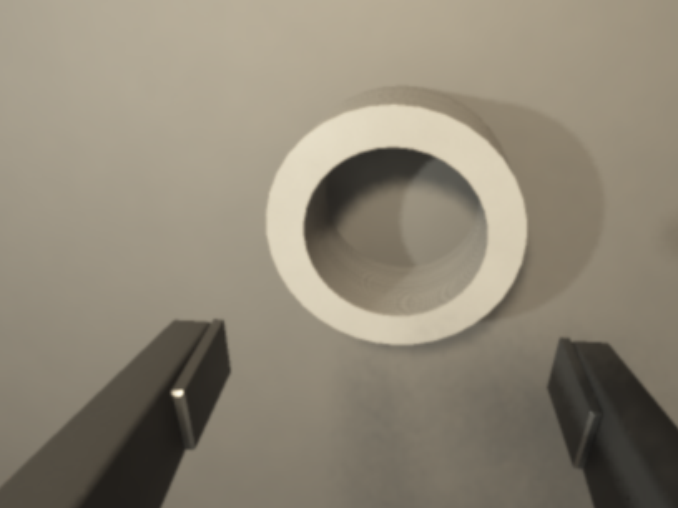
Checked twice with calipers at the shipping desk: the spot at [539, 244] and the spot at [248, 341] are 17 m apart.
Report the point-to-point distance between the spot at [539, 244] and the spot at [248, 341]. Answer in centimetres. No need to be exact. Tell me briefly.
I think there's been a mix-up: it looks like 17 cm, not 17 m.
